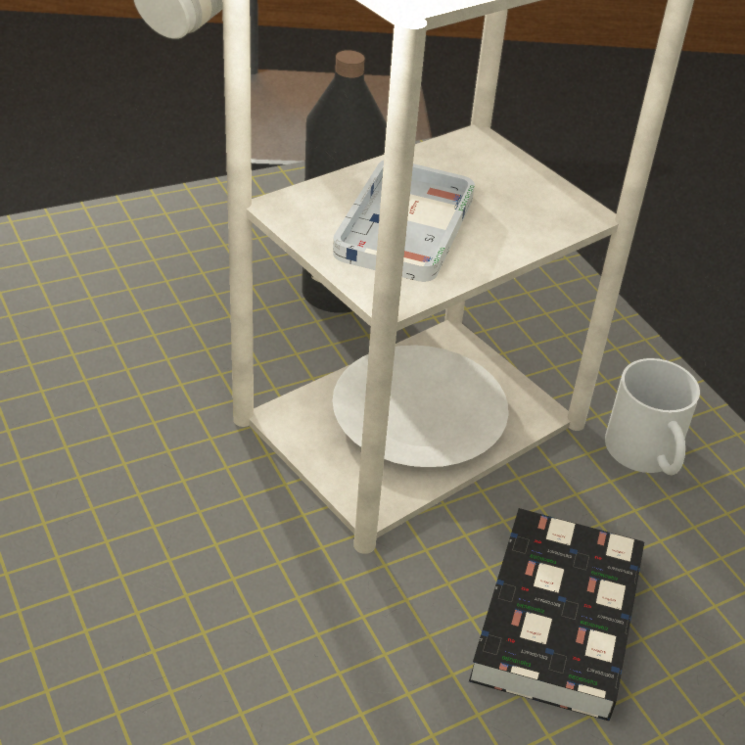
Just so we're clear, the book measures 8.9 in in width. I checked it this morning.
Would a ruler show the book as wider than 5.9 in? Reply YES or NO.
YES
